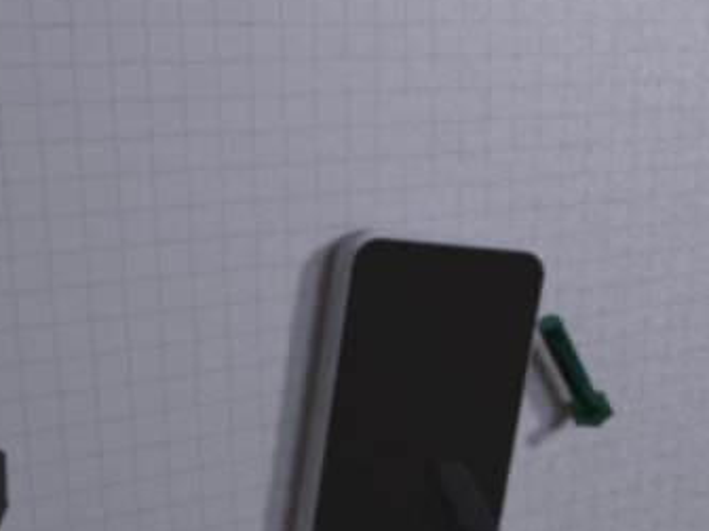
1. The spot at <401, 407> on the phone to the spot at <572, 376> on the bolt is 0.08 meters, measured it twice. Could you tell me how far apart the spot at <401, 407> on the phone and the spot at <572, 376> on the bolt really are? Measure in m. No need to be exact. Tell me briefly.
It's 0.08 meters, as stated.
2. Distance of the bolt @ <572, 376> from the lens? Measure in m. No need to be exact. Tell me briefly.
0.36 meters.
